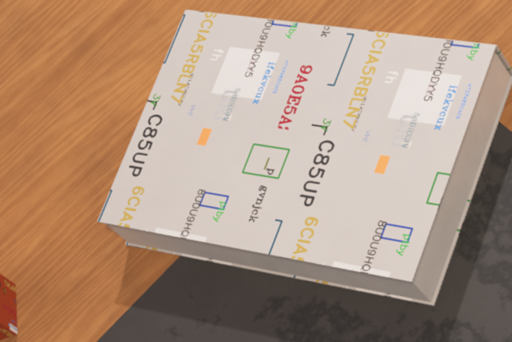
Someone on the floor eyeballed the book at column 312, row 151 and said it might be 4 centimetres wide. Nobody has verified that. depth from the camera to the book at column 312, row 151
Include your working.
Real size: about 15.8 cm
Edge pixels: (281, 275), (330, 26)
Size in pixels = sqrt((330 - 281)^2 + (275 - 26)^2) = 254 px
Focal length: about 1710 px
Depth = focal length * real size / size in pixels = 1710 * 15.8 / 254 = 106.4 cm
